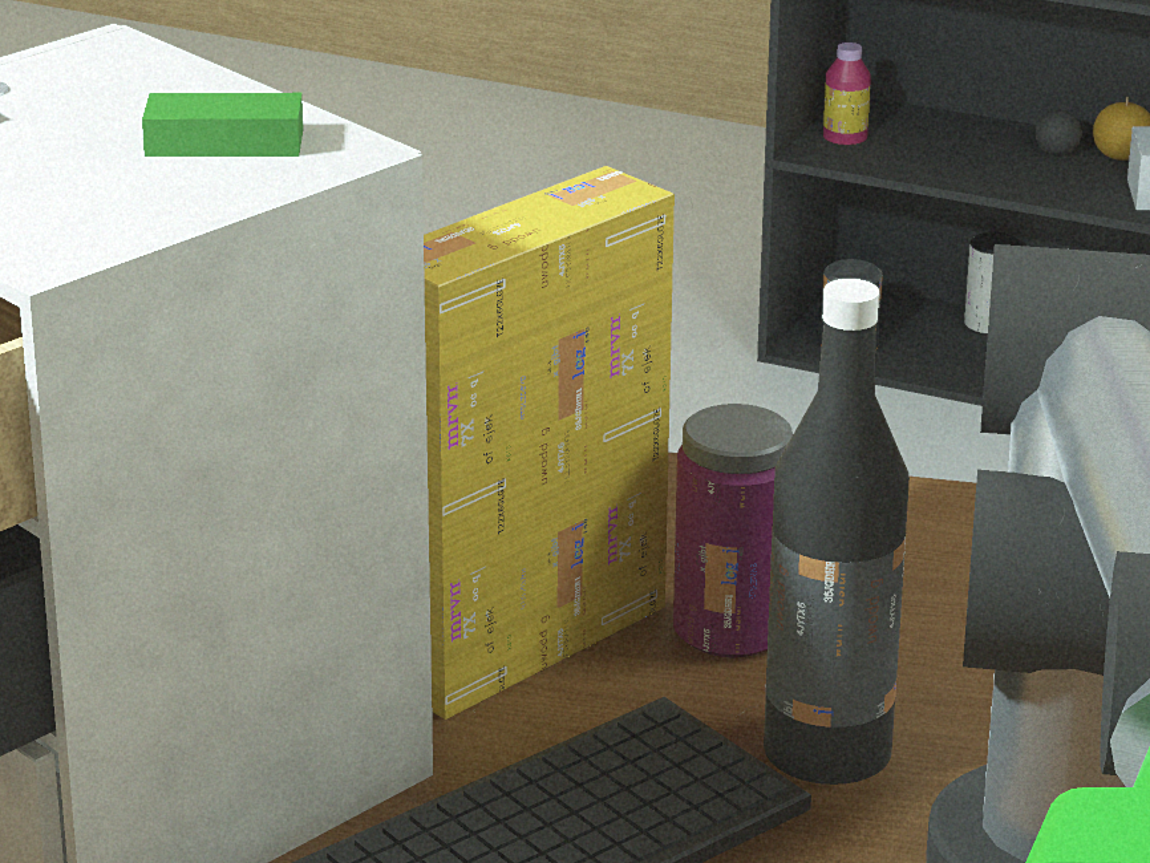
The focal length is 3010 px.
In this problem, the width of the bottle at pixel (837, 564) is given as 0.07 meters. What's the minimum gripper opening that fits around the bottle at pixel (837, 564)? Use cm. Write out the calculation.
Physical size: about 7.0 cm (given)
There's nothing to calculate: the width is 7.0 cm.
